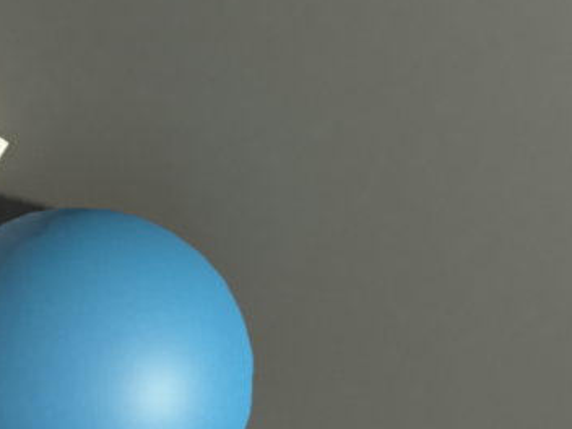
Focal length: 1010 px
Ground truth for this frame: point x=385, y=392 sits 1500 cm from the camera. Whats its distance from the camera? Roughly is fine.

It looks closer to 15 cm, so I'd double-check that 1500 cm.

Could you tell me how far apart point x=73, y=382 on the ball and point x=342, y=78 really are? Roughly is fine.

5 cm

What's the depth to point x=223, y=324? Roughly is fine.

12 cm

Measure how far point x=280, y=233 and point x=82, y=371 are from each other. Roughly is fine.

4 cm

